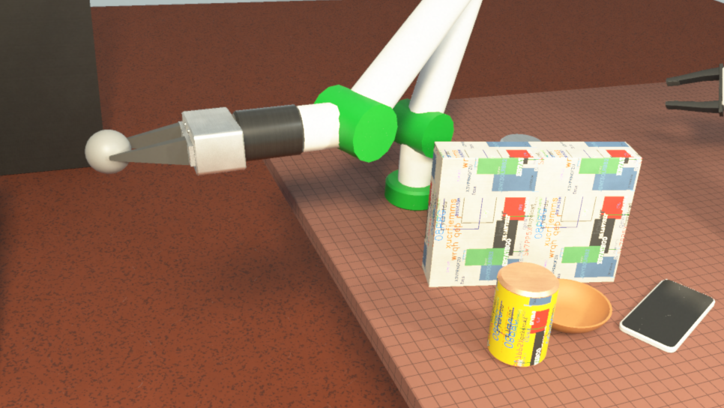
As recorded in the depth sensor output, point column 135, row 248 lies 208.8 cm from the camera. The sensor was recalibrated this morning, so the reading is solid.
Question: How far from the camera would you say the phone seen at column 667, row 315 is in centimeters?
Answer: roughly 85.9 cm

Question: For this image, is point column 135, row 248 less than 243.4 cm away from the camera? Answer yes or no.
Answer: yes

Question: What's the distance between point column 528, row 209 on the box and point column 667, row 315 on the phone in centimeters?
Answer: roughly 19 cm

